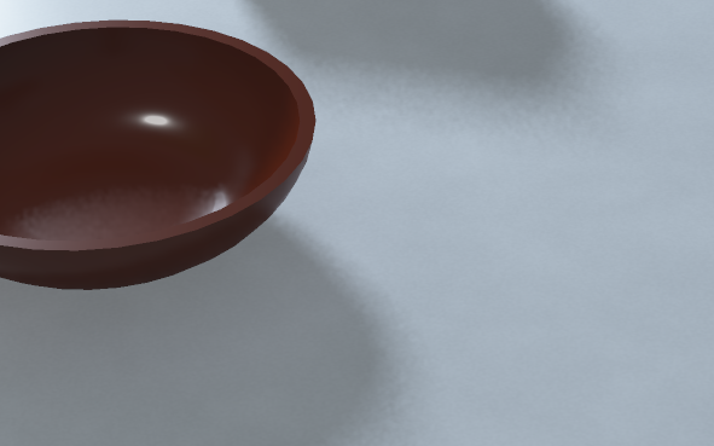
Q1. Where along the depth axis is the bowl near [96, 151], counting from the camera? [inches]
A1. 18.7 in.

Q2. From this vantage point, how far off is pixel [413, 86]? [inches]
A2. 19.7 in.

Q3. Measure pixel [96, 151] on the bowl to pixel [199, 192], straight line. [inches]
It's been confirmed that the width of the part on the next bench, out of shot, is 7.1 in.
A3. 1.1 in.

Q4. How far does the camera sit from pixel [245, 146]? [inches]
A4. 18.4 in.

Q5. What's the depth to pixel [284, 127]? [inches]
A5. 18 in.

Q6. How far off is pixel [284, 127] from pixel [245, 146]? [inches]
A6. 0.5 in.

